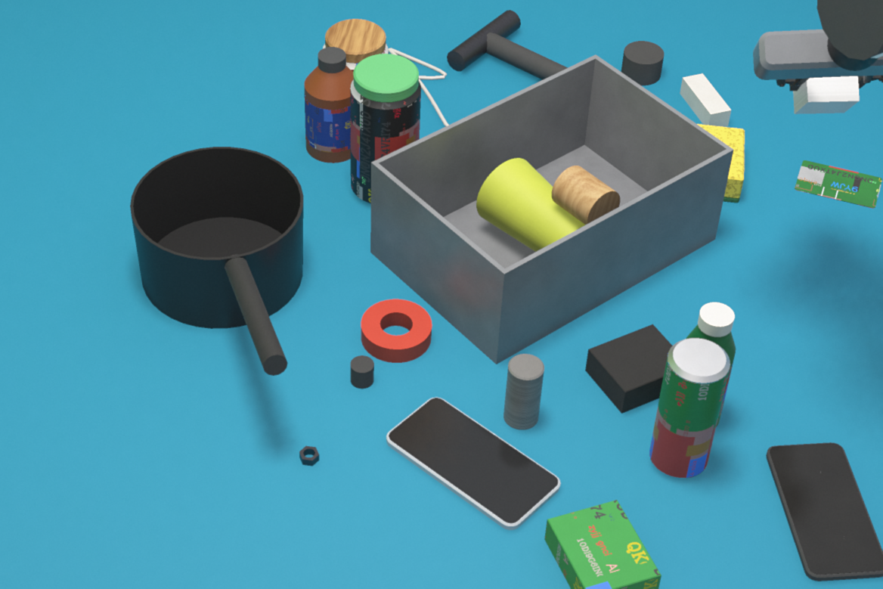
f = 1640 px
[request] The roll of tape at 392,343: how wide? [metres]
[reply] 0.07 metres
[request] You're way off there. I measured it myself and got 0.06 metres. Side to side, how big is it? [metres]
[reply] 0.06 metres
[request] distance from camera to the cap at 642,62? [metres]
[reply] 1.66 metres
